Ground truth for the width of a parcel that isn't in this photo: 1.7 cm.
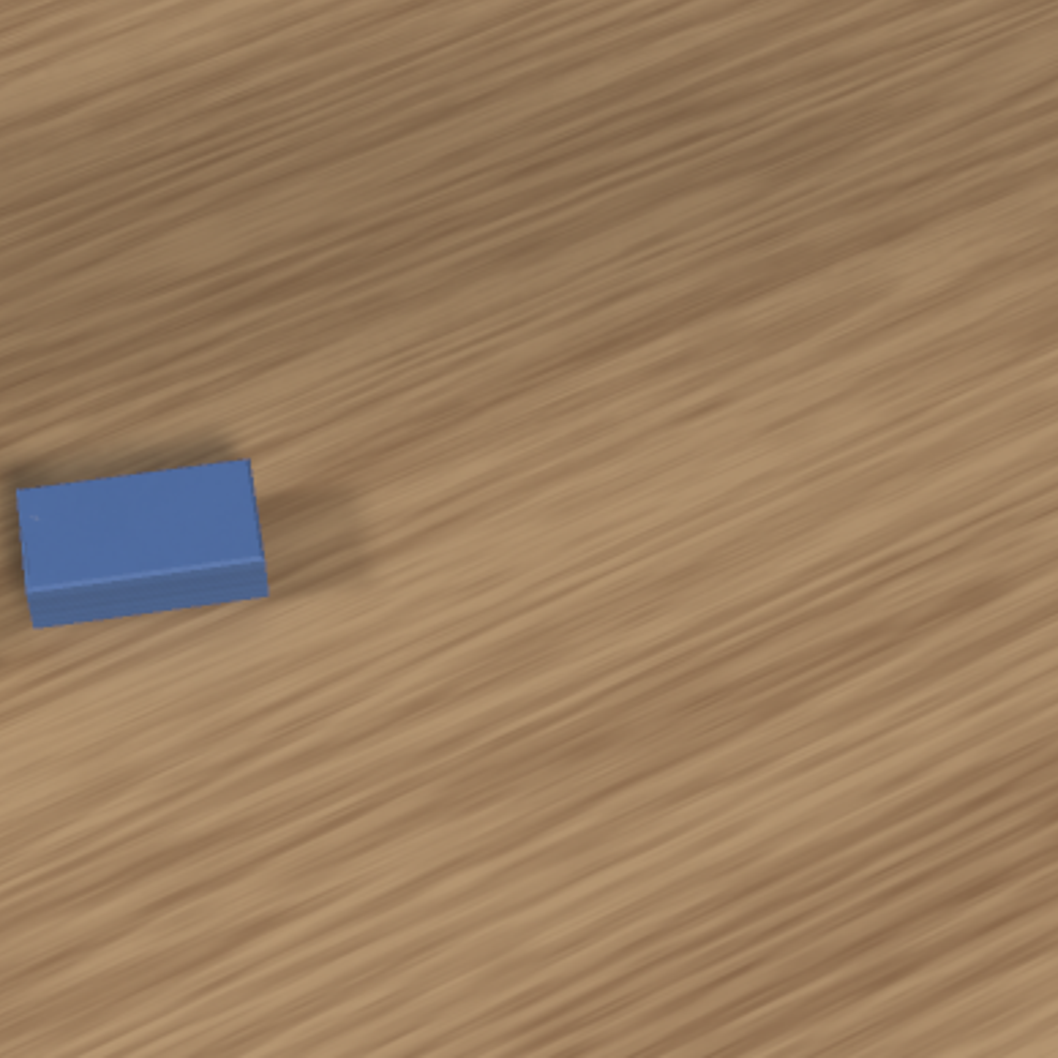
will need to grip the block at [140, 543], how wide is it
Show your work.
Depth: about 71.6 cm
Edges: (132, 477), (150, 612)
Apparent size = sqrt((150 - 132)^2 + (612 - 477)^2) = 136 px
Focal length: about 3310 px
Physical size = depth * apparent size / focal length = 71.6 * 136 / 3310 = 2.9 cm
